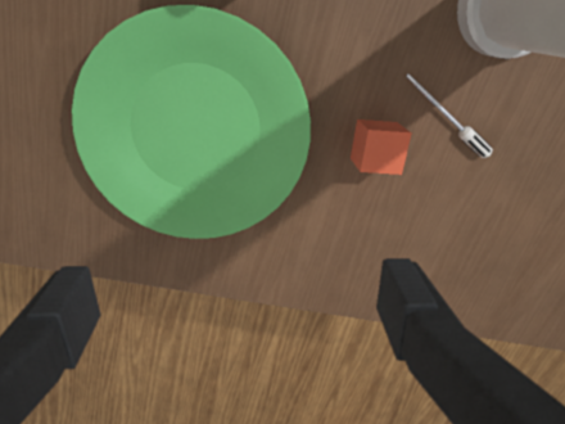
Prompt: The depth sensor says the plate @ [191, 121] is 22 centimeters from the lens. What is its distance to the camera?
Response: 22 centimeters.

